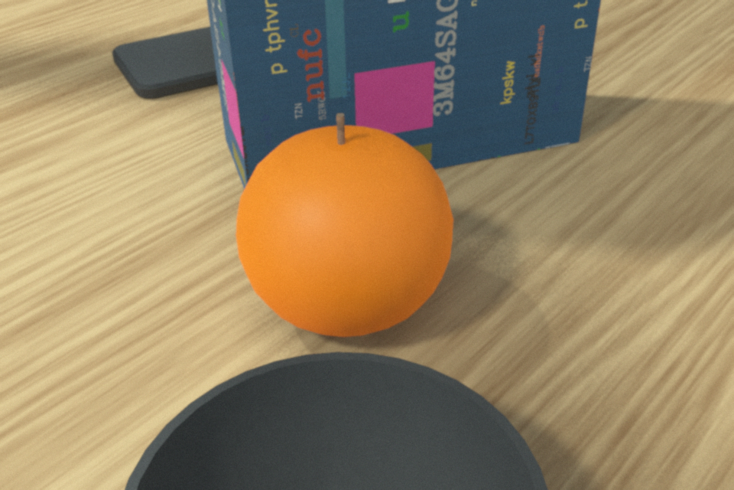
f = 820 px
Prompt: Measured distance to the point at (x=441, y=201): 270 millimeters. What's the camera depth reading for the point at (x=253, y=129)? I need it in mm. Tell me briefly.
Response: The distance between the lens and the point at (x=253, y=129) is 342 millimeters.

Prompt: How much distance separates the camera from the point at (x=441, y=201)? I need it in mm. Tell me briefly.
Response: In camera coordinates, the point at (x=441, y=201) has a depth of 270 millimeters.

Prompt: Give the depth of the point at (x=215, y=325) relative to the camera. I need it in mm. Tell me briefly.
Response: The distance from the camera to the point at (x=215, y=325) is 300 millimeters.

